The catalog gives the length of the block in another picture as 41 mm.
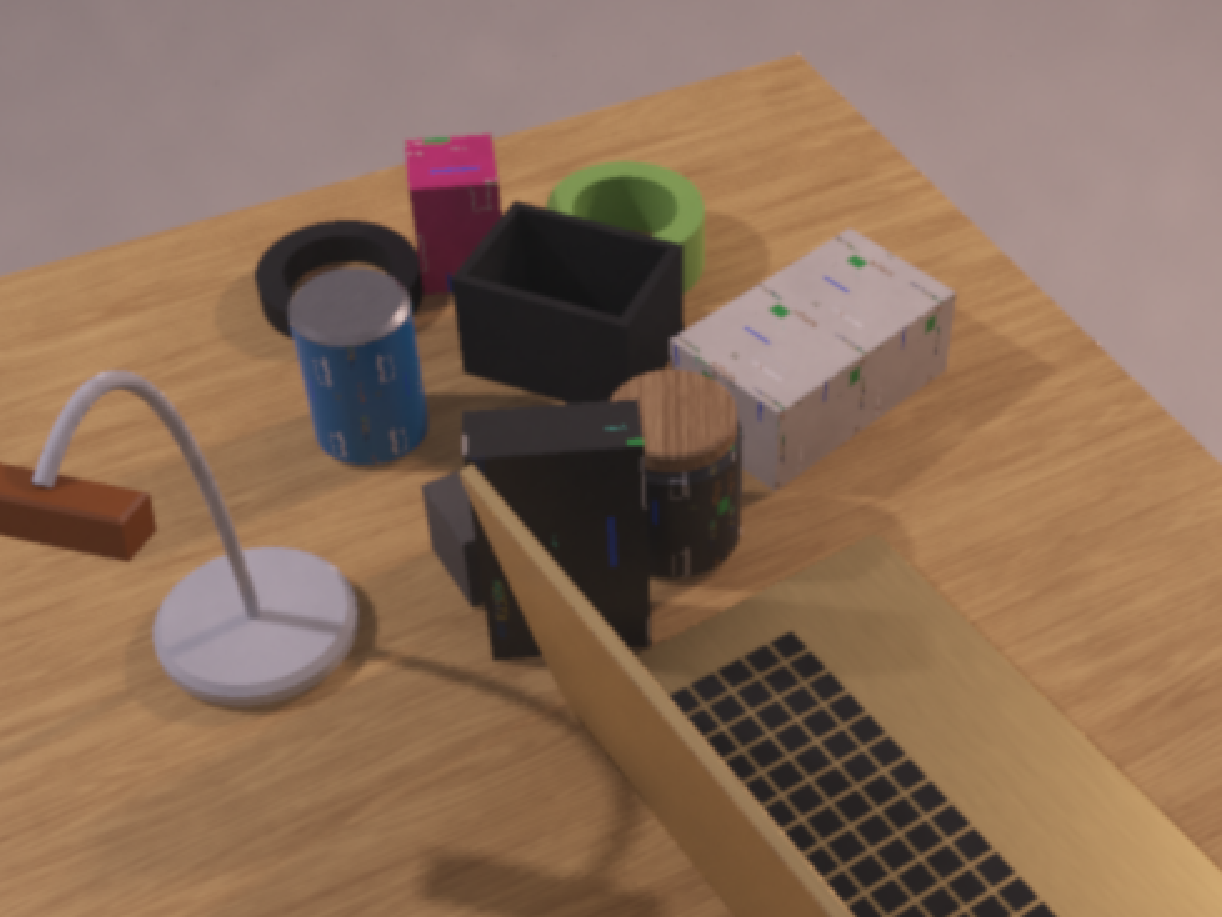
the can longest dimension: 123 mm.
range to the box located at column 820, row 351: 1136 mm.
